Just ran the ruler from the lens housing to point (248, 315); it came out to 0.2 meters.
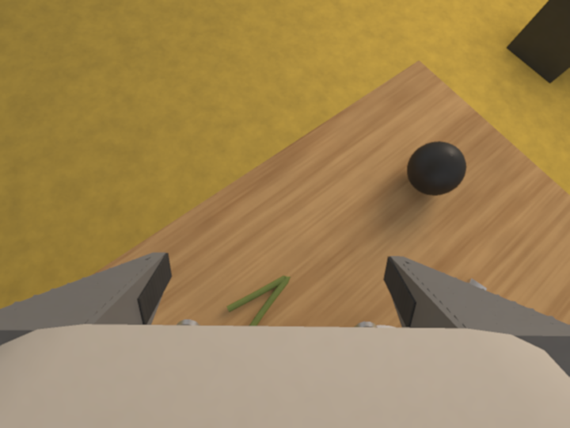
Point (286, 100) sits 1.165 meters from the camera.
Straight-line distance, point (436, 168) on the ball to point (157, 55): 1.267 meters.
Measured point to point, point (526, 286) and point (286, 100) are 1.067 meters apart.
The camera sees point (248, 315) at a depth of 0.2 meters.
